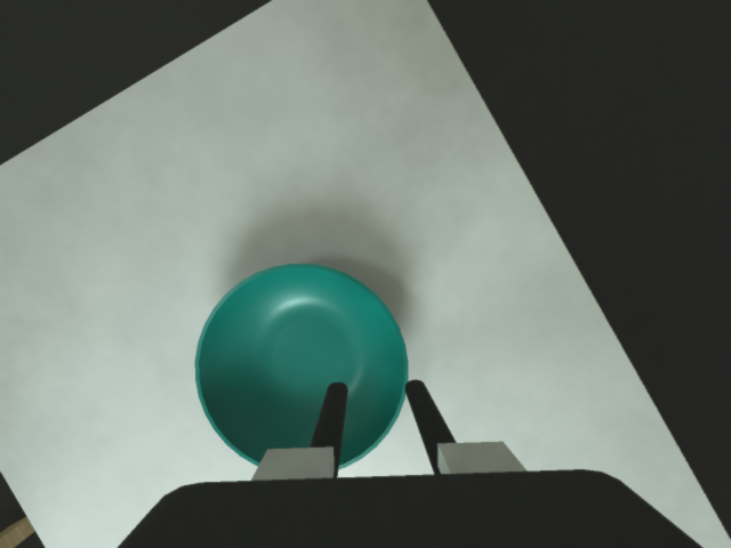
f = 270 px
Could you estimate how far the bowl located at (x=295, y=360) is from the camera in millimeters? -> 233 mm
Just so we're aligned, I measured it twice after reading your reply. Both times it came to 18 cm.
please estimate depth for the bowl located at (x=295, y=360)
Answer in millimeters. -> 180 mm
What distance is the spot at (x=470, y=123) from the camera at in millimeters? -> 178 mm
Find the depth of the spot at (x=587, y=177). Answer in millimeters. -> 661 mm
